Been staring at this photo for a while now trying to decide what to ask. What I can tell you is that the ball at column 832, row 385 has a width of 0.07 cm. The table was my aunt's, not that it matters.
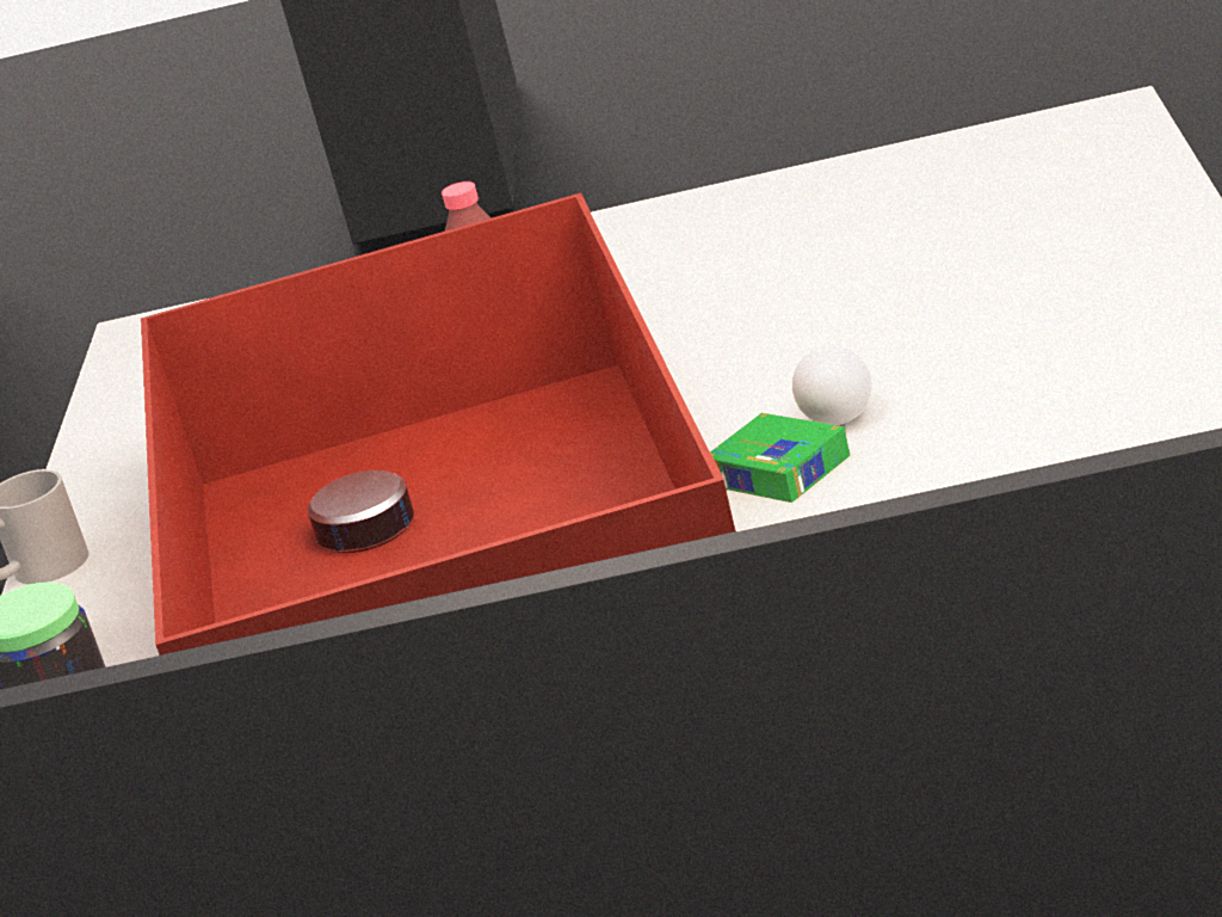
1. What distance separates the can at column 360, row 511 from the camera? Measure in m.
2.23 m
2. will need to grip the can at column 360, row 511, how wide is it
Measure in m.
0.08 m
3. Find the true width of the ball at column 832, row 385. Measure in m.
I think there's been a mix-up: it looks like 0.07 m, not 0.07 cm.
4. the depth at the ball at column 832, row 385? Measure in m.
2.22 m
